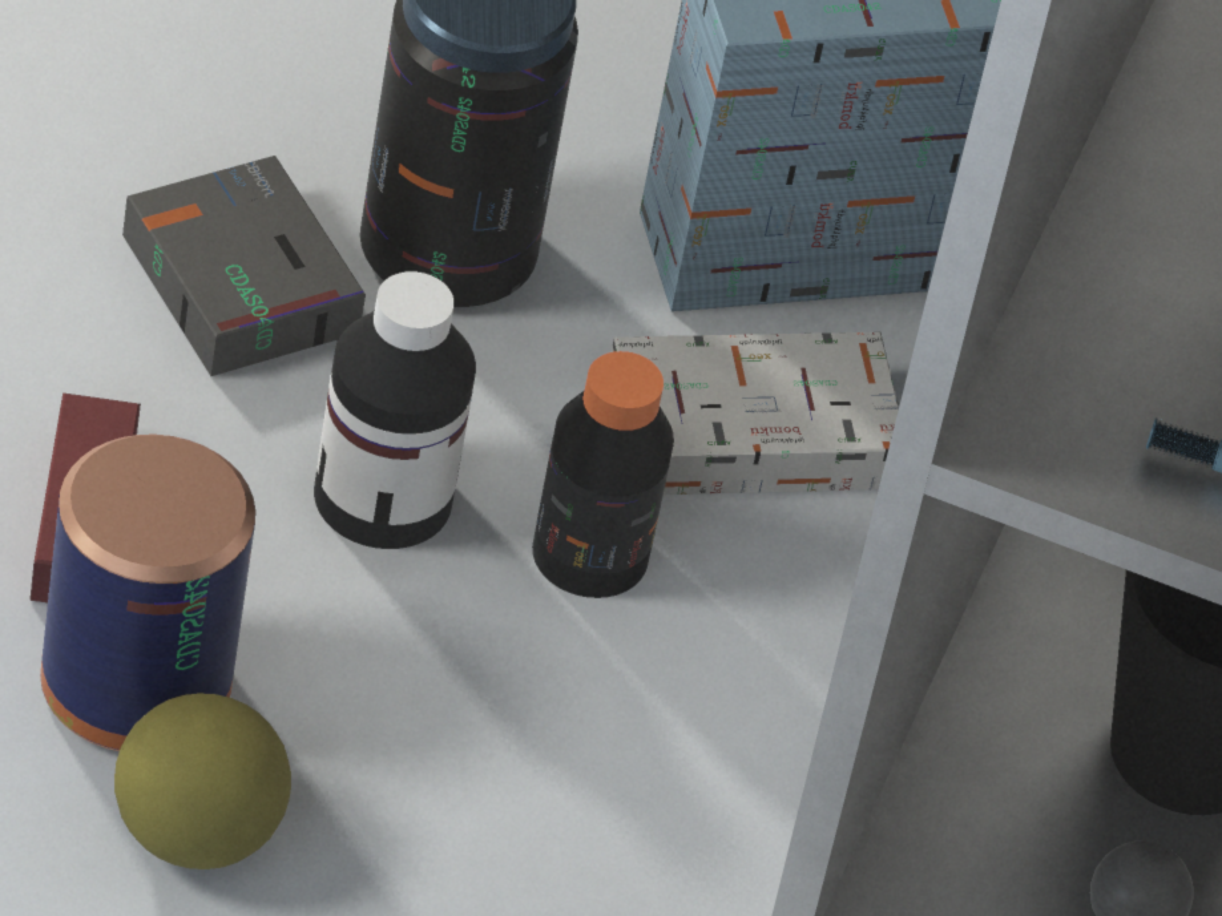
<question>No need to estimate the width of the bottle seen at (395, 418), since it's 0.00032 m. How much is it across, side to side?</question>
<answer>Roughly 0.05 m. The 0.00032 m figure must have the wrong number or unit.</answer>
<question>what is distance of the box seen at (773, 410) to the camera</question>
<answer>Depth: 2.62 m.</answer>
